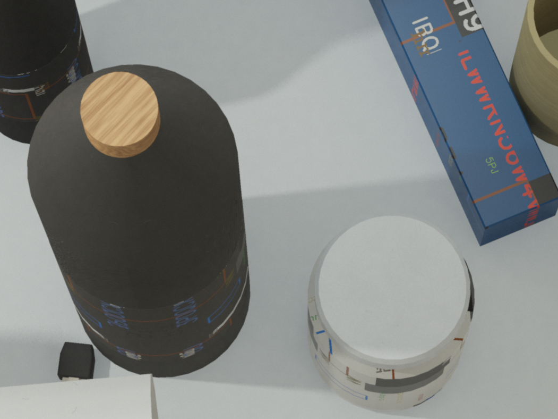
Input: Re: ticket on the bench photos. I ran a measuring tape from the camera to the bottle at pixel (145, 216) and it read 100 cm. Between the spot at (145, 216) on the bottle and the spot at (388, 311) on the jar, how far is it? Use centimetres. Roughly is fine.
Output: 18 cm
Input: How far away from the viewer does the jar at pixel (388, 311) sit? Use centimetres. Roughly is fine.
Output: 114 cm
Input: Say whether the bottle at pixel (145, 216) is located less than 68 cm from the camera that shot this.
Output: no
